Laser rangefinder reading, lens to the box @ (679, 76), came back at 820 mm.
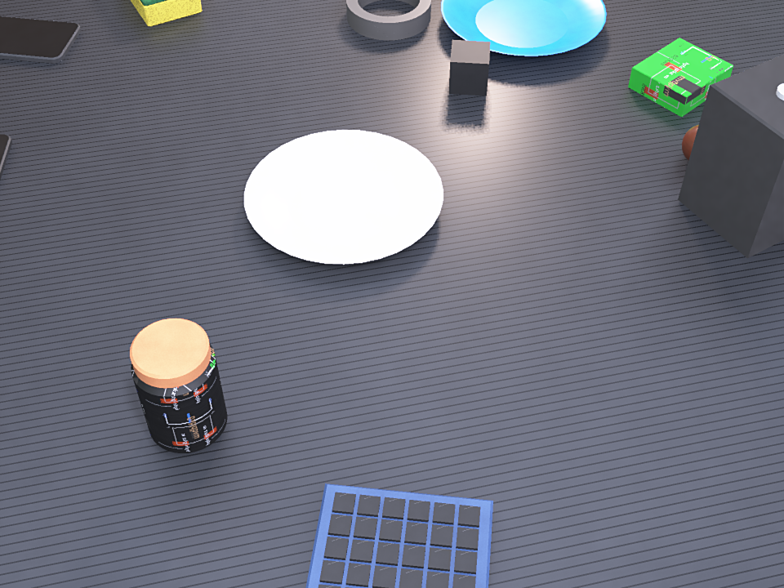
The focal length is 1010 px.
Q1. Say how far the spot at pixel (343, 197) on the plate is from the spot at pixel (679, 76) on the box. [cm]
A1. Straight-line distance, the spot at pixel (343, 197) on the plate to the spot at pixel (679, 76) on the box: 29.7 centimetres.

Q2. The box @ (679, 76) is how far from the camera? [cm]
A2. The distance from the camera to the box @ (679, 76) is 82 centimetres.

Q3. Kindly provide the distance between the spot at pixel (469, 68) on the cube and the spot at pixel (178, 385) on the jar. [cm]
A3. A string stretched from the spot at pixel (469, 68) on the cube to the spot at pixel (178, 385) on the jar would measure 39.5 centimetres.

